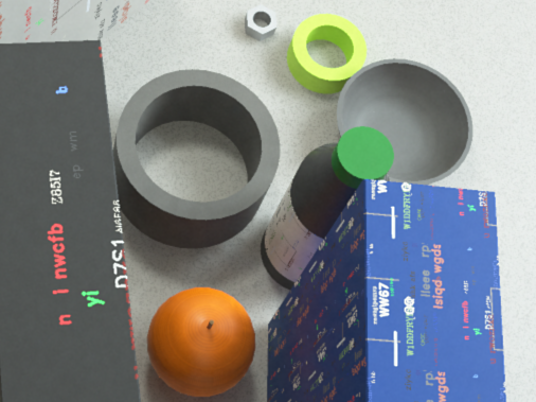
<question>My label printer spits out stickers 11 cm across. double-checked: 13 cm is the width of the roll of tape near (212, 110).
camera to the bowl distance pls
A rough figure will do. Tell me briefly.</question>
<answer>Along the camera's viewing axis, the bowl is 113 cm out.</answer>
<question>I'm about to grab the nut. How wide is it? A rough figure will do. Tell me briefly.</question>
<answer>Measured across, the nut comes to 3 cm.</answer>
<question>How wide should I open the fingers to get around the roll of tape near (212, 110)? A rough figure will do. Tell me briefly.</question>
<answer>The roll of tape near (212, 110) measures 13 cm across.</answer>
